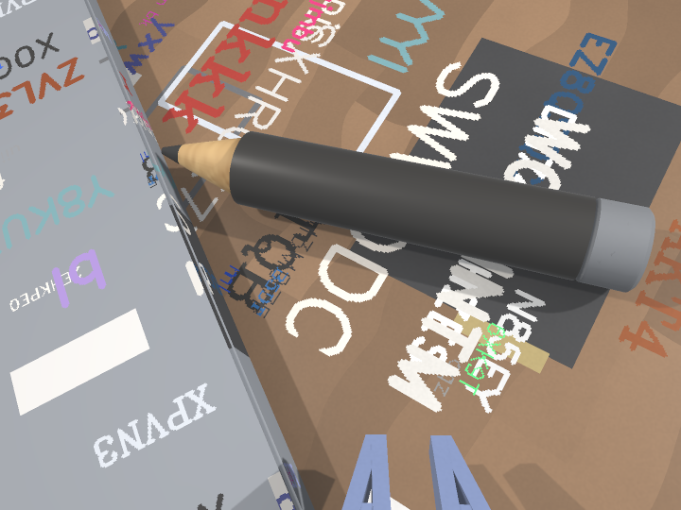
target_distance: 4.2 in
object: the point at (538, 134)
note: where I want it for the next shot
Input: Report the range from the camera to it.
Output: 5.9 in.
